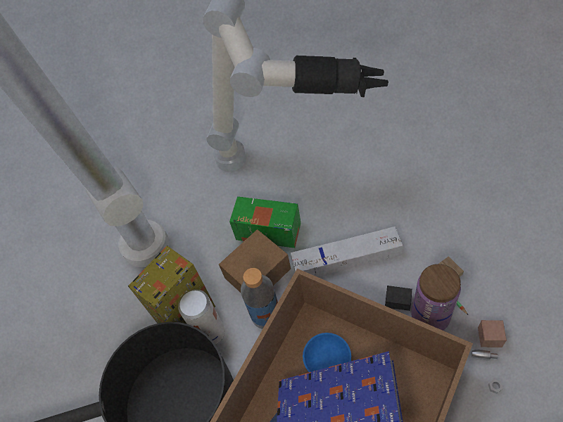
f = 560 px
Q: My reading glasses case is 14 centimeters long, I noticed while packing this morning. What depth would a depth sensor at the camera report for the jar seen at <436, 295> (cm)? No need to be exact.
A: 87 centimeters
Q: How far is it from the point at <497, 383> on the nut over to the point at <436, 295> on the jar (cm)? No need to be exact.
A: 20 centimeters
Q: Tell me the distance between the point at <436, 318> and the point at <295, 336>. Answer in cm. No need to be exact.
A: 25 centimeters
